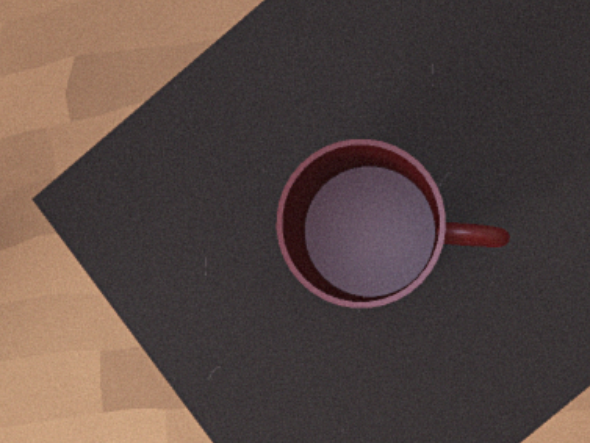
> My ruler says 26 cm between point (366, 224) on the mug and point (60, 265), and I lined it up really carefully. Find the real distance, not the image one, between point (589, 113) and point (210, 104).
About 30.3 cm.
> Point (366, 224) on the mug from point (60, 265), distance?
26 cm.
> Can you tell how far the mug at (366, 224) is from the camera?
About 62.2 cm.
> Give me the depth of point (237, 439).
About 63.2 cm.
